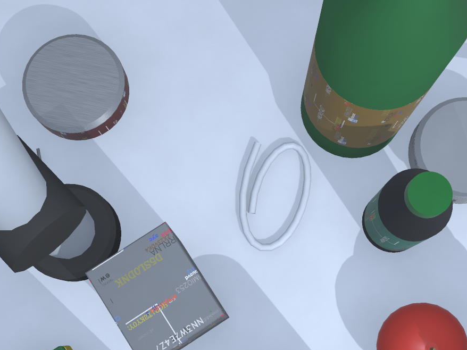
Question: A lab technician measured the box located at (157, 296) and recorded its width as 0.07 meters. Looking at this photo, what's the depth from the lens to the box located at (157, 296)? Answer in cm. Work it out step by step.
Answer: True size = 7.0 cm, as given
Opposite edges: (115, 322), (198, 269)
Size in pixels = √((198 - 115)² + (322 - 269)²) = 98 px
Focal length ≈ 820 px
Depth = focal length · true size / size in pixels = 820 · 7.0 / 98 = 58.6 cm
